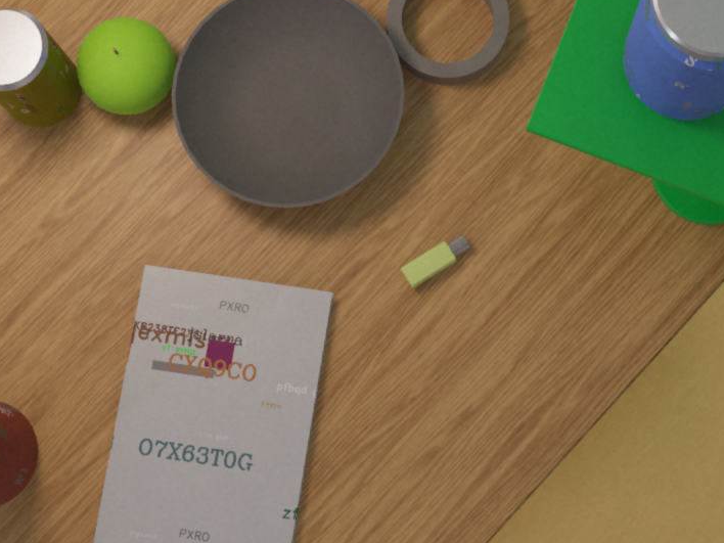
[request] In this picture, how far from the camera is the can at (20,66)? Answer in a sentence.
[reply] It's 1.23 metres away.
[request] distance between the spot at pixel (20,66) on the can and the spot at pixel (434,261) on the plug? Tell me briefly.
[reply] ~0.35 metres
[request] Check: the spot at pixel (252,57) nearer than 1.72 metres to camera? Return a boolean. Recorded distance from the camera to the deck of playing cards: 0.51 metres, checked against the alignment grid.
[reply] True.
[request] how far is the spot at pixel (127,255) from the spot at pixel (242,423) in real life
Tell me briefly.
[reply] approx 0.17 metres
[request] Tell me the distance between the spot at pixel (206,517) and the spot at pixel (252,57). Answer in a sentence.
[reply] My estimate is 0.37 metres.
